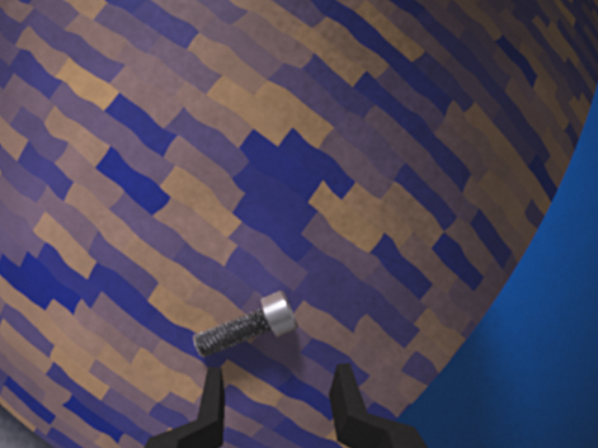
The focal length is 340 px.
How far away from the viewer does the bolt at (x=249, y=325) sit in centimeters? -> 18.9cm
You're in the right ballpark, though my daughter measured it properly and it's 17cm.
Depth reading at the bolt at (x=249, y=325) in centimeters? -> 17cm
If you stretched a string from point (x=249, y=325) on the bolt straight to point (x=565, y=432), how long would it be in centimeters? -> 229.4cm
